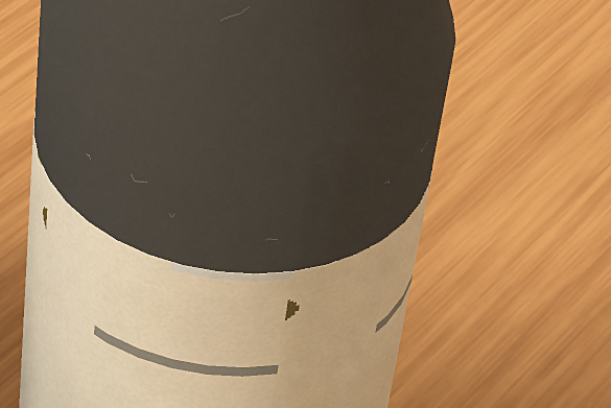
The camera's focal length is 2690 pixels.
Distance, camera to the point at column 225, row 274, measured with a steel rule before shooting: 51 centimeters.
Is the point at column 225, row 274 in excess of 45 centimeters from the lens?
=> yep
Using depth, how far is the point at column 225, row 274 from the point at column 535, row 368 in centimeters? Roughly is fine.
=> roughly 22 centimeters
